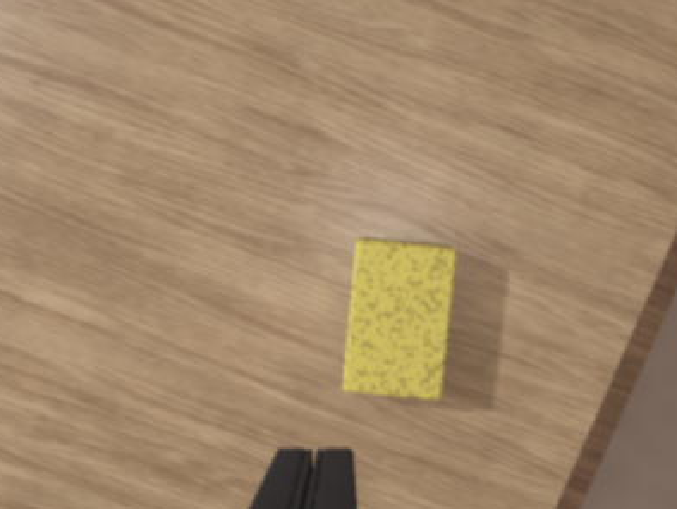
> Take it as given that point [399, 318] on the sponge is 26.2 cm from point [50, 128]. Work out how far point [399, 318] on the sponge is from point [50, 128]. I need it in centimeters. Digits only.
26.2
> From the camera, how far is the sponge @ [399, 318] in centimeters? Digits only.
37.9
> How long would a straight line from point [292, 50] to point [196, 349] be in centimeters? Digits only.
21.1
